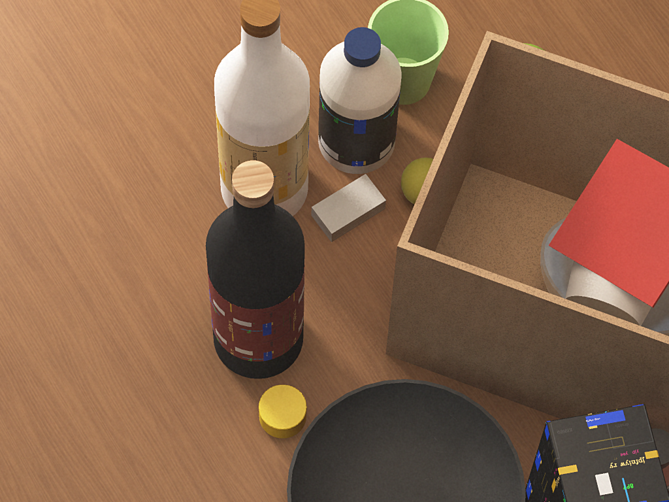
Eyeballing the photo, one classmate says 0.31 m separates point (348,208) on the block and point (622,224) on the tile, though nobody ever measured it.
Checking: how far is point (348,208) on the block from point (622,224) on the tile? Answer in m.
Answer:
About 0.28 m.
